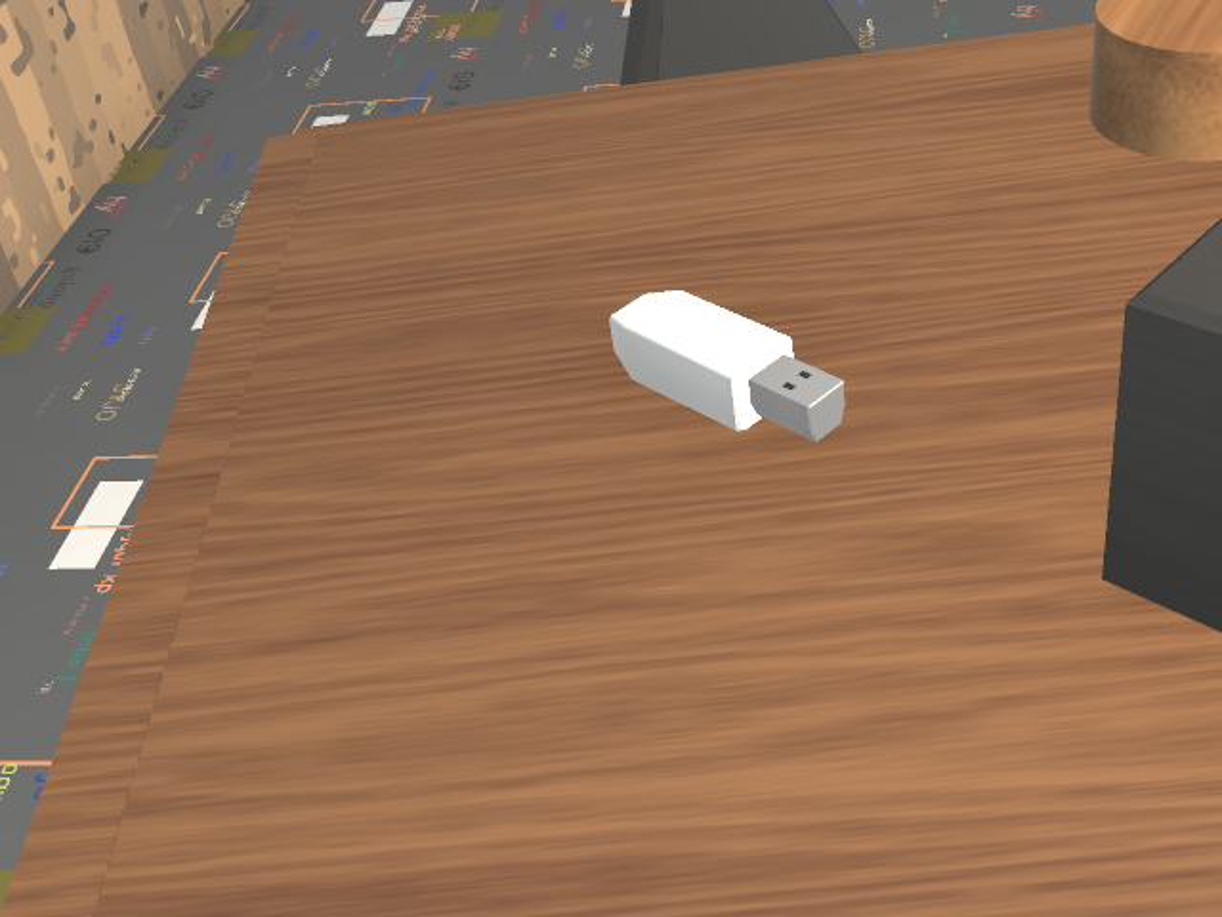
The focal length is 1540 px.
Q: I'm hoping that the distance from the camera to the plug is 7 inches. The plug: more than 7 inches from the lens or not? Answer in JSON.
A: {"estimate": true}
